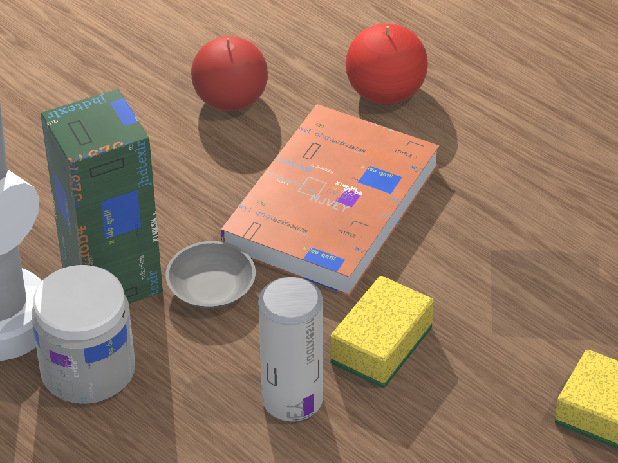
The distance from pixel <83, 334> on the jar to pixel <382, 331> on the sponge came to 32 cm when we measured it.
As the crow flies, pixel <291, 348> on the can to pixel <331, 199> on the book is 32 cm.
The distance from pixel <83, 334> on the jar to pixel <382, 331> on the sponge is 32 cm.
